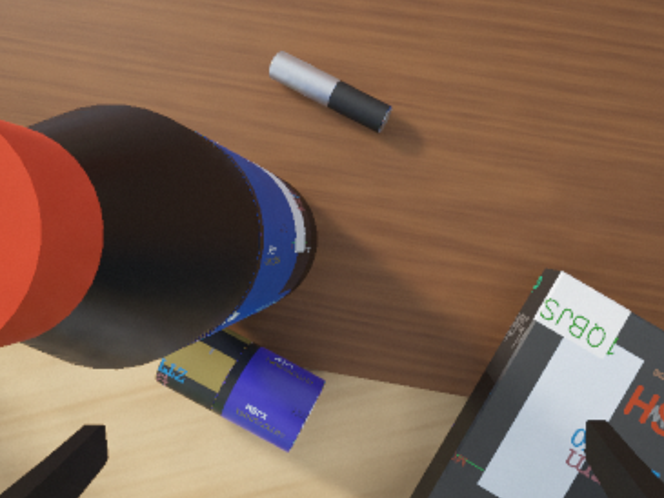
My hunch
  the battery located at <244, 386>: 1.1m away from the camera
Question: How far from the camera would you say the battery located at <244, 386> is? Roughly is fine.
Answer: Its depth is about 0.18m.

